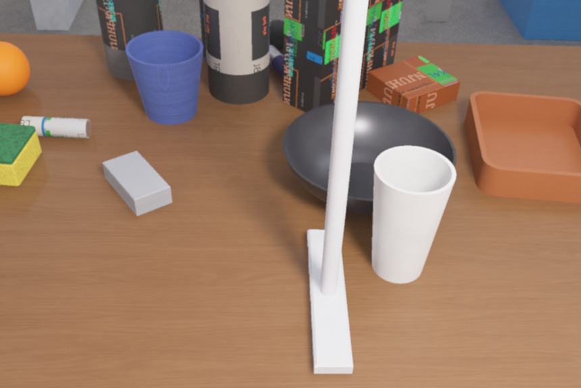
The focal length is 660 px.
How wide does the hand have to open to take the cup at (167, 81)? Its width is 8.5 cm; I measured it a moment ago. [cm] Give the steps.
Real size ≈ 8.5 cm (given)
There's nothing to calculate: the width is 8.5 cm.
